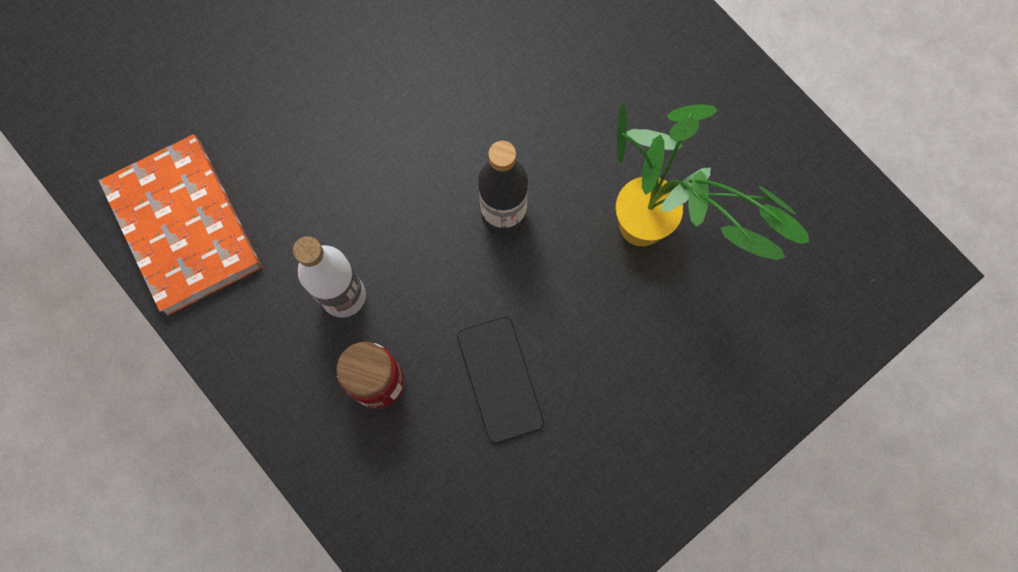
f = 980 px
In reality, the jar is 0.07 meters wide.
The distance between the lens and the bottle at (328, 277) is 1.12 meters.
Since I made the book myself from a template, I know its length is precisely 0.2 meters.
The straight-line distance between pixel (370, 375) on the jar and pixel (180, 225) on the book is 0.35 meters.
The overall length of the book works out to 0.2 meters.
